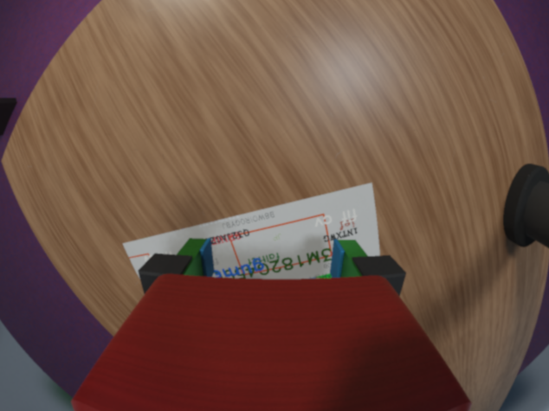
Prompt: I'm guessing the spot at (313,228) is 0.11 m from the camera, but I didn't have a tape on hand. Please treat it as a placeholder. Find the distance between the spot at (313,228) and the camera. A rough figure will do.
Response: 0.17 m

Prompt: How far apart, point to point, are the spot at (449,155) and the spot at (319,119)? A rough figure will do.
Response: 0.11 m

